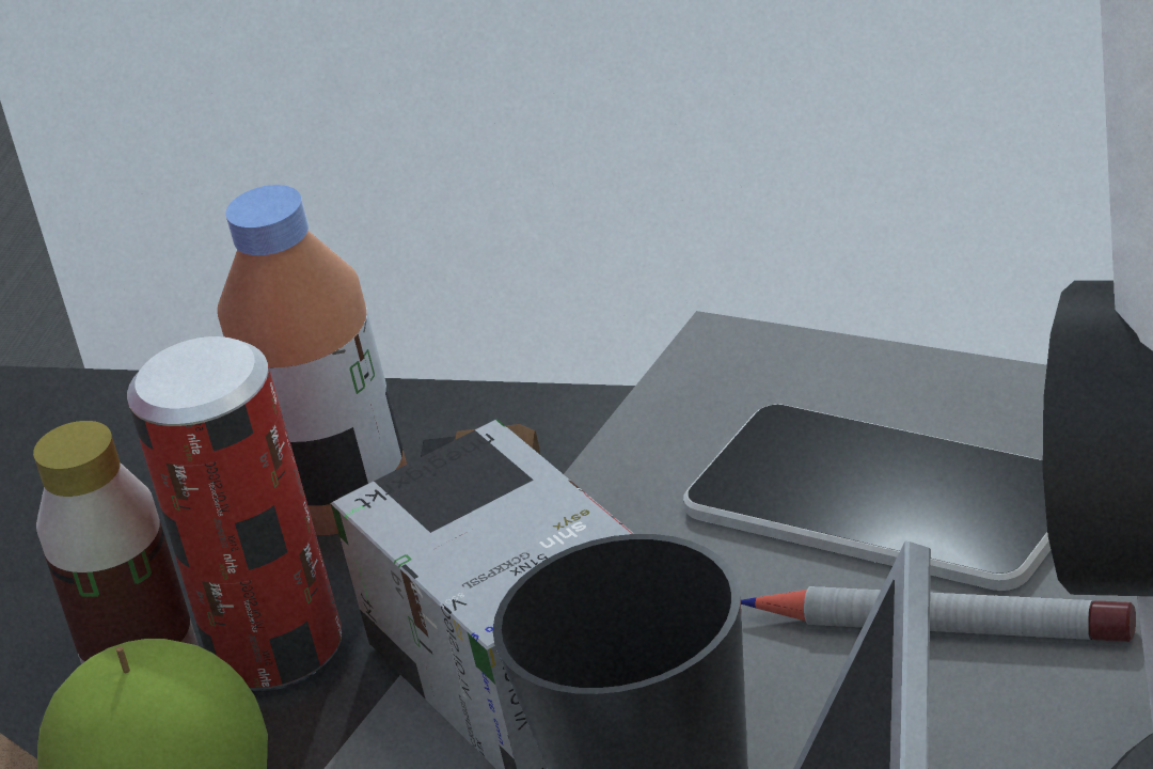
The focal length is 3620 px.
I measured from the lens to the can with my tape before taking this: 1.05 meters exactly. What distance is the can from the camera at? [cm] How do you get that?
Distance from the camera: about 105.0 cm (given)
So the depth is 105.0 cm.
